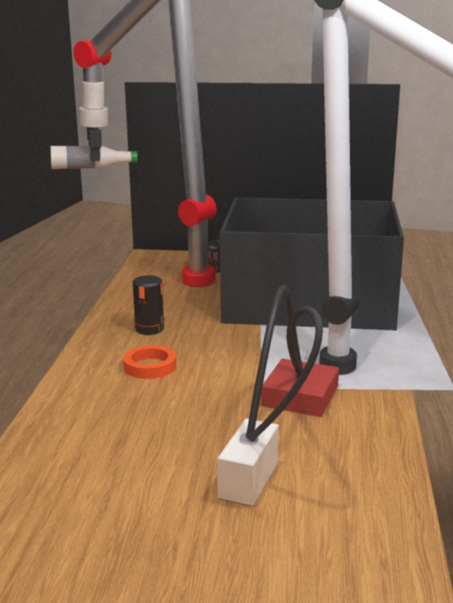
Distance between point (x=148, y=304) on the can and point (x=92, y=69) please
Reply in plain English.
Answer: approx 703 millimetres
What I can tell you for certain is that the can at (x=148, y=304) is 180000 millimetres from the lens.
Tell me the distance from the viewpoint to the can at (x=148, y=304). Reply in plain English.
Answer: About 1770 millimetres, going by the photo. Is 180000 millimetres a typo?
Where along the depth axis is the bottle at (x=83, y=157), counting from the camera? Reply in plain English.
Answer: 2159 millimetres or so.
